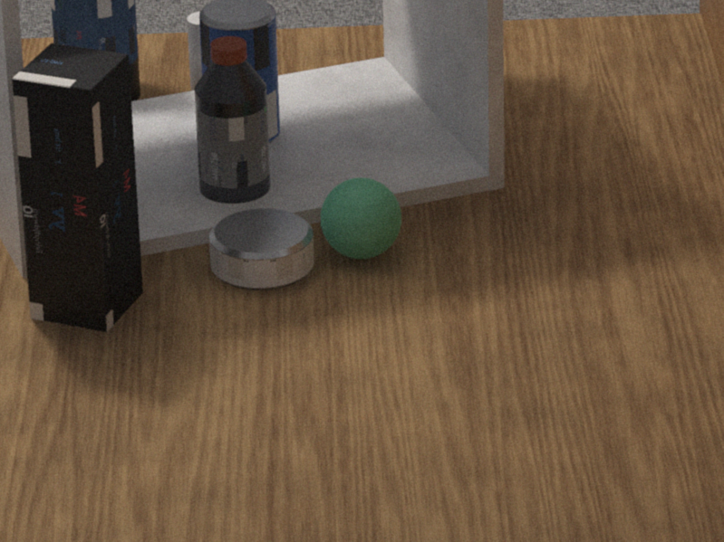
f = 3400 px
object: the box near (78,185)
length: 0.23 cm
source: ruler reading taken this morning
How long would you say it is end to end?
It looks closer to 0.23 metres, so I'd double-check that 0.23 cm.

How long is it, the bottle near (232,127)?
I'd put the bottle near (232,127) at 0.14 metres.

